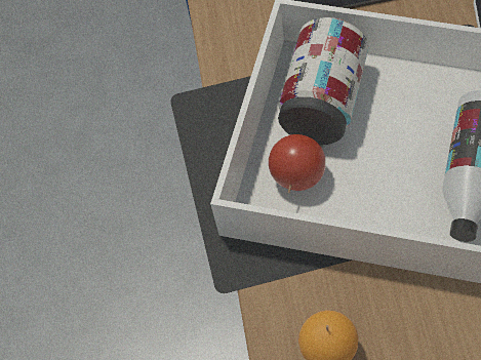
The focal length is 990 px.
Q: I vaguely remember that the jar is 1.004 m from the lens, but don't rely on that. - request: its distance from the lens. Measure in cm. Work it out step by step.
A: Real span ≈ 14.5 cm
Edge pixels: (308, 135), (341, 20)
Apparent span = √((341 − 308)² + (135 − 20)²) = 120 px
Depth = focal length × real span / apparent span = 990 × 14.5 / 120 = 119.6 cm
